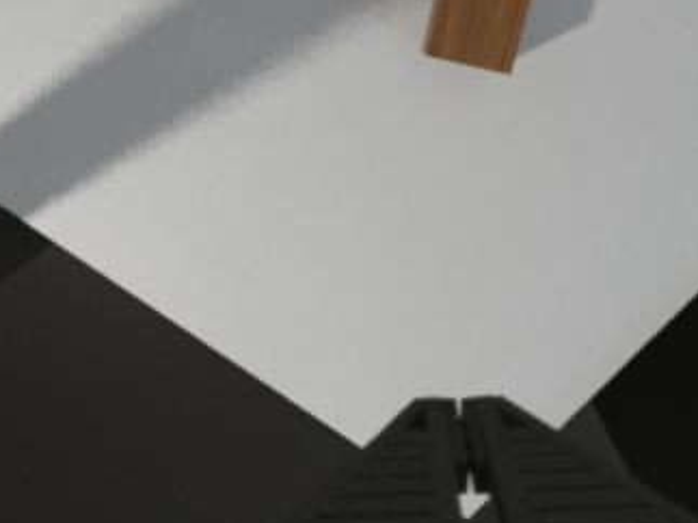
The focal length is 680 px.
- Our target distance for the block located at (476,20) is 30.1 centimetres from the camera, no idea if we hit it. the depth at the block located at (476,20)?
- about 29.6 centimetres
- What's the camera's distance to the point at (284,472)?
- about 142.3 centimetres
